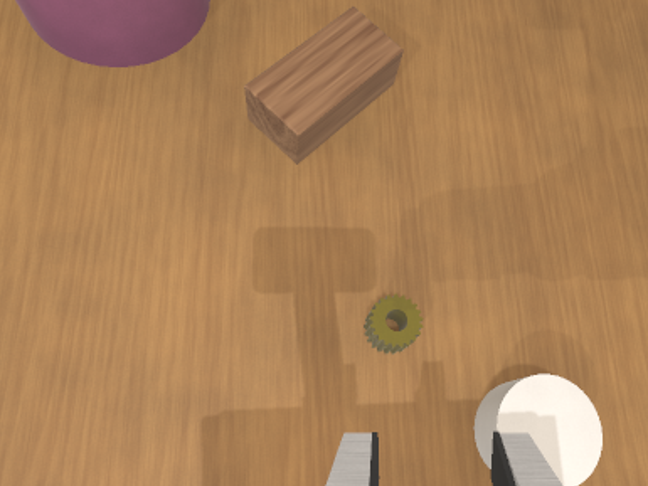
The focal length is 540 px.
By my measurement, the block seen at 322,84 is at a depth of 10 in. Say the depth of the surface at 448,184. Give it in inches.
10.8

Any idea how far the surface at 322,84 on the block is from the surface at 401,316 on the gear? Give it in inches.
4.5

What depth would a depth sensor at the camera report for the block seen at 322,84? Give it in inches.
10

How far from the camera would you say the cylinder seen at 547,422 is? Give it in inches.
8.2

